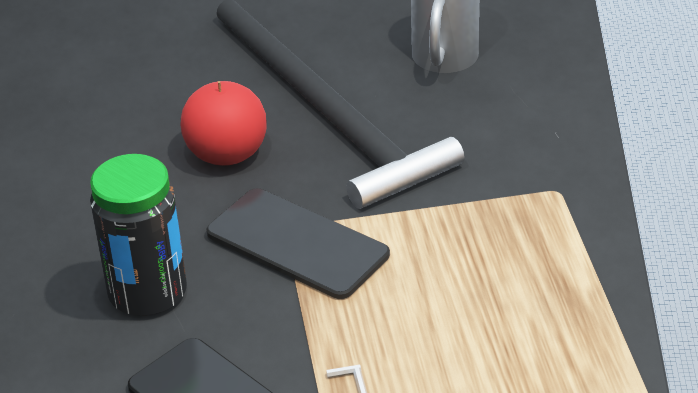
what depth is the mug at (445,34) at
The camera is 152 cm from the mug at (445,34).

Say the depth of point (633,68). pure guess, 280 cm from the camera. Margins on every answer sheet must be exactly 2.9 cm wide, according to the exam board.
Looks like 303 cm.

